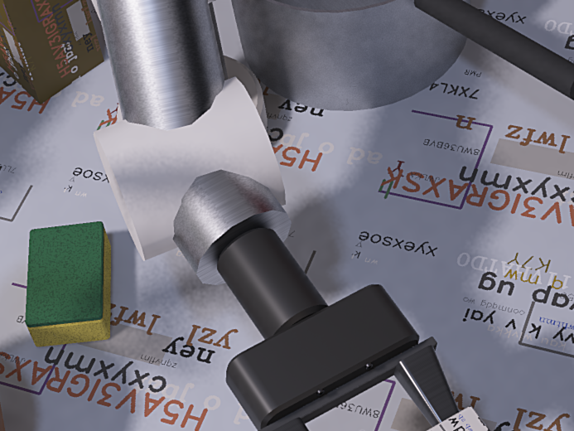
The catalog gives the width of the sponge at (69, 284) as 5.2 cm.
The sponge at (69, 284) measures 5.2 cm across.
